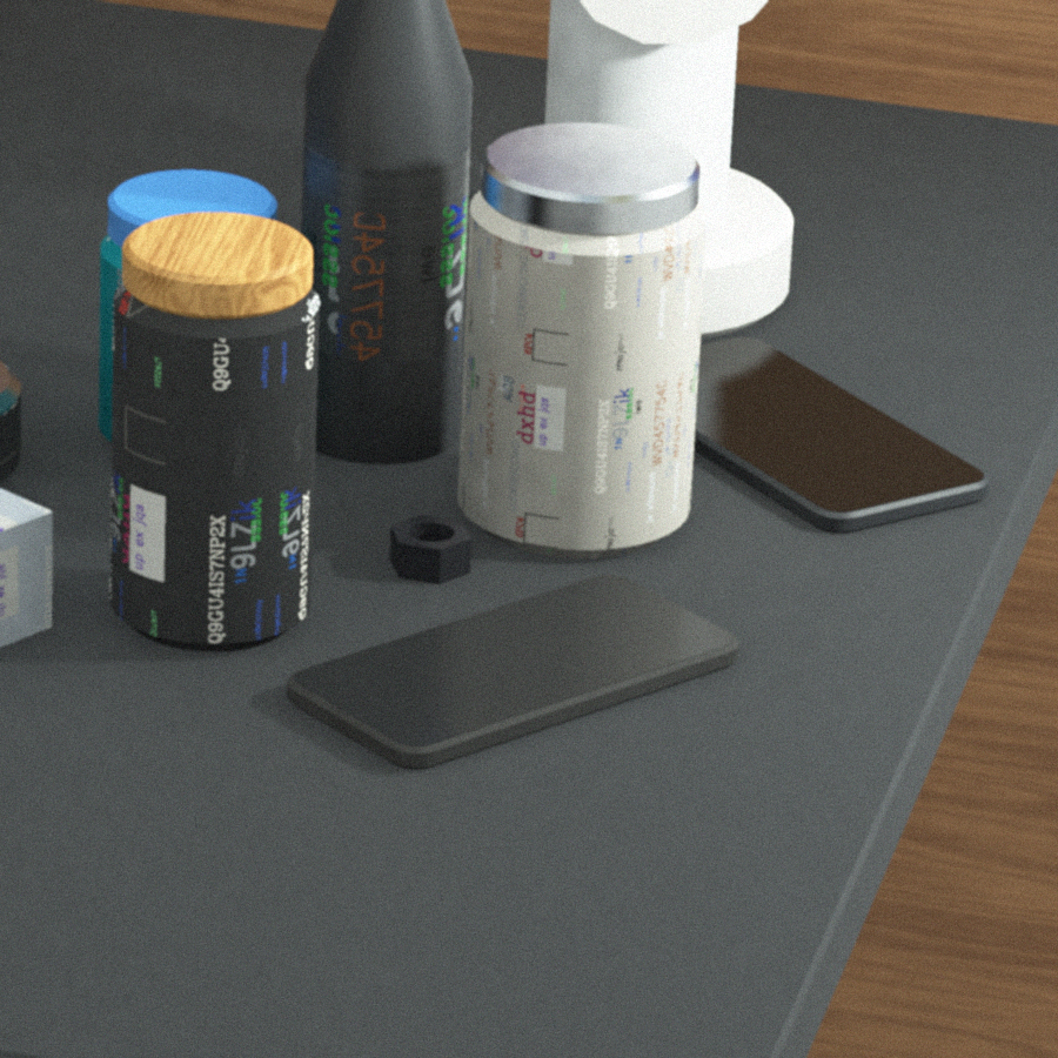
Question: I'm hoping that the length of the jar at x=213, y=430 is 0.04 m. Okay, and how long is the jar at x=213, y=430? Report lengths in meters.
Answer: The span of the jar at x=213, y=430 along its longest direction is 0.15 m.

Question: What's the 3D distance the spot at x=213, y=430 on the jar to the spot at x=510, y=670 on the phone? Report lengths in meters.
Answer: Between the spot at x=213, y=430 on the jar and the spot at x=510, y=670 on the phone, the distance is 0.13 m.

